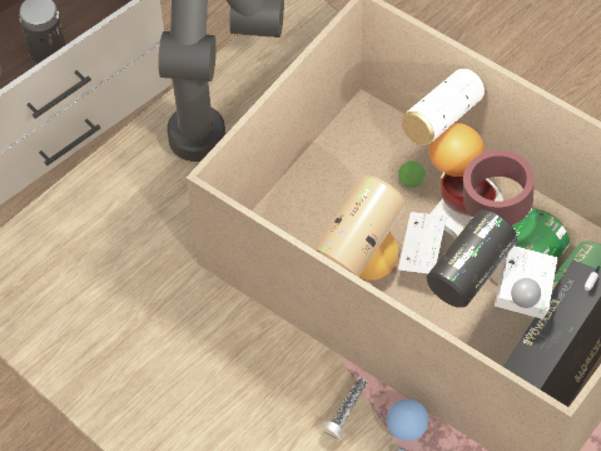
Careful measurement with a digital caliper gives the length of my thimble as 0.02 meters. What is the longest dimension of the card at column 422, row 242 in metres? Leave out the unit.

0.08

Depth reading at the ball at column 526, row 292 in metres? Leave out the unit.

2.21

